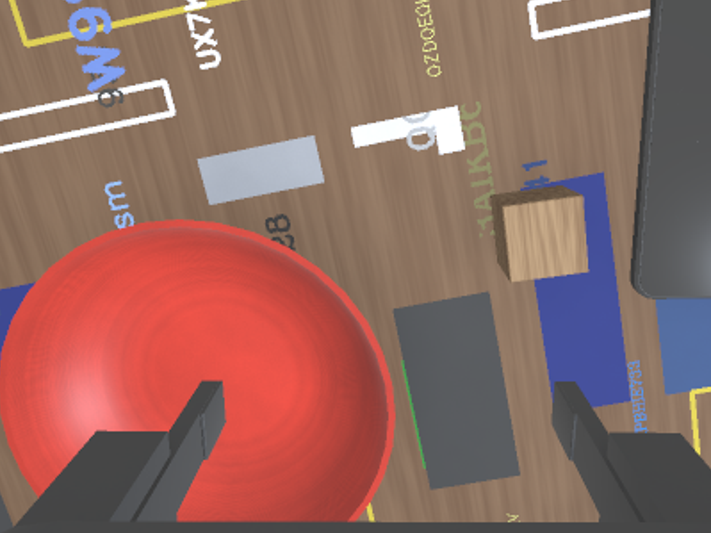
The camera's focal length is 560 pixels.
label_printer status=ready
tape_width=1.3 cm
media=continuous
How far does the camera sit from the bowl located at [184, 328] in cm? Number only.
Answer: 28
